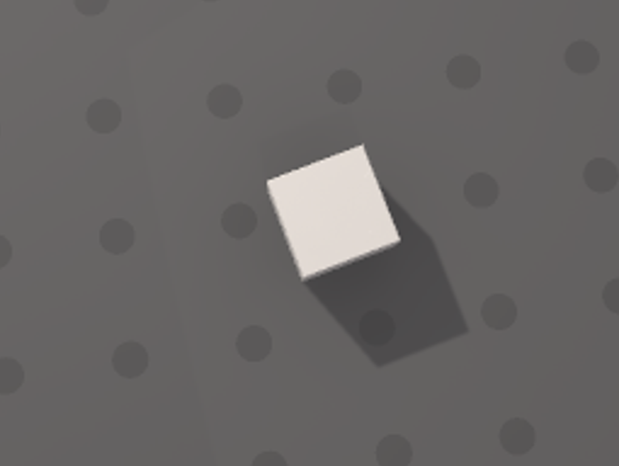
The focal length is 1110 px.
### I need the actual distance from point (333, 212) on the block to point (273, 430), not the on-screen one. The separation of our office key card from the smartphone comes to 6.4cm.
about 7cm

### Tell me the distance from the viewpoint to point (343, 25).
about 33.8cm

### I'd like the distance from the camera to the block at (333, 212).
about 30.5cm

